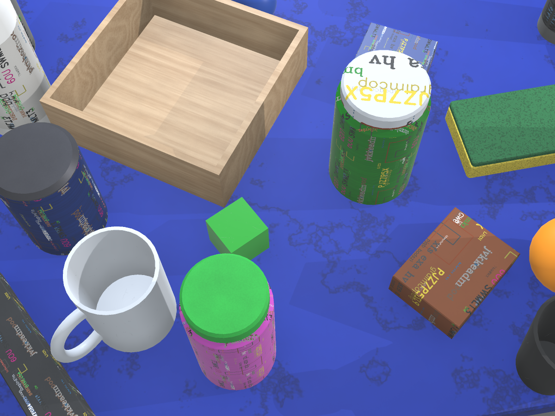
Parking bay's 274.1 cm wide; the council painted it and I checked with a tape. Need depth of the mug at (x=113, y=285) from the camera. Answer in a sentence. The mug at (x=113, y=285) sits 61.2 cm from the camera.
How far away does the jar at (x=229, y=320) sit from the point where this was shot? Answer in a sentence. Relative to the camera, the jar at (x=229, y=320) sits at a depth of 45.7 cm.
